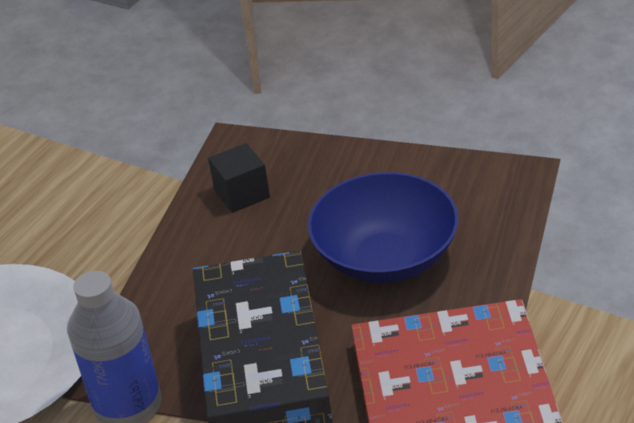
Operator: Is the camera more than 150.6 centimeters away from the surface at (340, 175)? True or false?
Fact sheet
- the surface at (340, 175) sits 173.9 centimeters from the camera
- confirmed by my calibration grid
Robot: true
